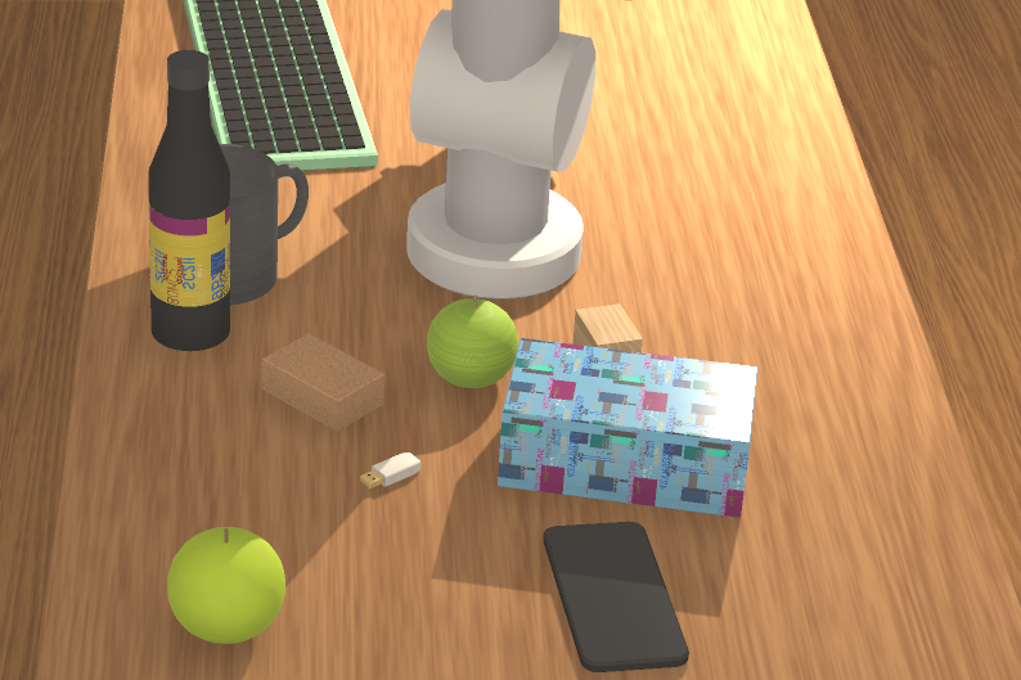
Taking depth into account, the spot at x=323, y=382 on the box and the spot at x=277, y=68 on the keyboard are 0.5 m apart.
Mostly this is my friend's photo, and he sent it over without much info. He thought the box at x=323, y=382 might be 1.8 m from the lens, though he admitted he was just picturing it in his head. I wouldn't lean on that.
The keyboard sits 2.4 m from the camera.
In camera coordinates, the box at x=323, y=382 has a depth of 1.9 m.
